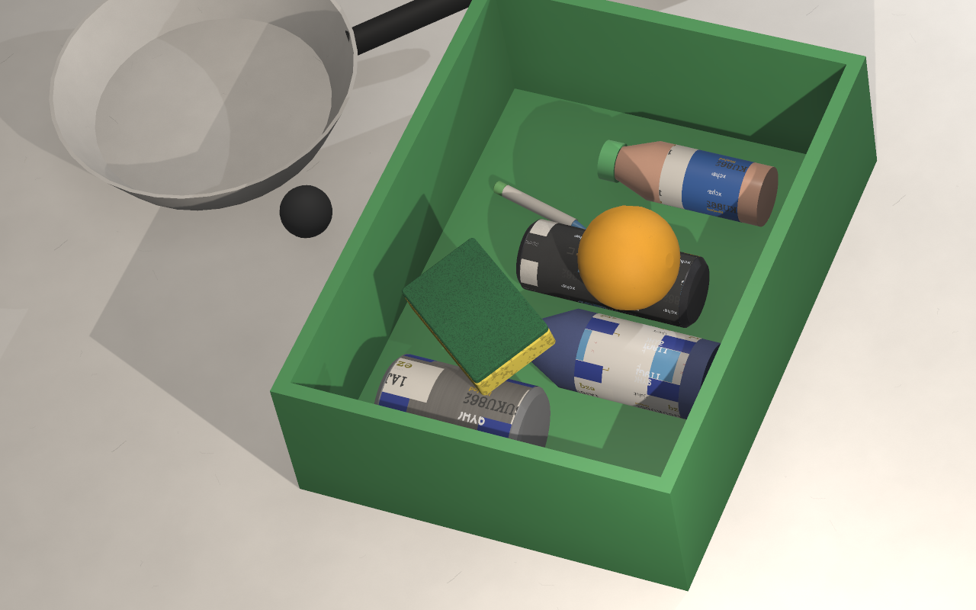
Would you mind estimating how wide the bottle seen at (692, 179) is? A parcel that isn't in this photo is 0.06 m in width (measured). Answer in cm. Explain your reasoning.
Distance ≈ 314.4 cm
Opposite edges: (680, 207), (694, 148)
Size in the image = √((694 - 680)² + (207 - 148)²) = 61 px
Focal length ≈ 4270 px
Actual size = distance × size in the image / focal length = 314.4 × 61 / 4270 = 4.5 cm
